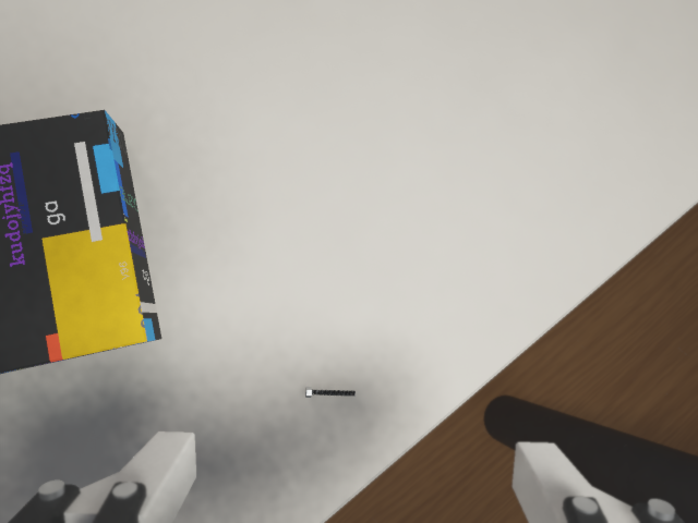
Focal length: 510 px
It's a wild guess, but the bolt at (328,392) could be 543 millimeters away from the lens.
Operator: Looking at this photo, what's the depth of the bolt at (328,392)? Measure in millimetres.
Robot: 250 millimeters.
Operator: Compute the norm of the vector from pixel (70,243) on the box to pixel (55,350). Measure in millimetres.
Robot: Somewhere around 45 millimeters.
